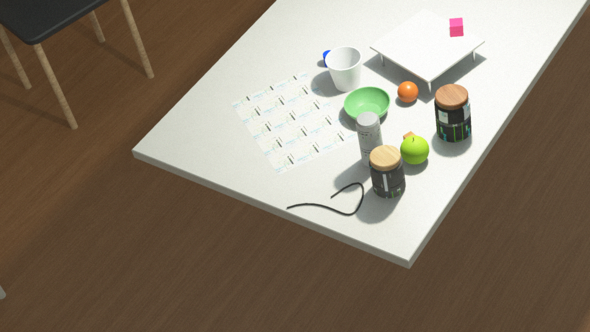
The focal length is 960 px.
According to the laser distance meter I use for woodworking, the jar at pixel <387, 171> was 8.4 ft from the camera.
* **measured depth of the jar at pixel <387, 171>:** 8.4 ft.
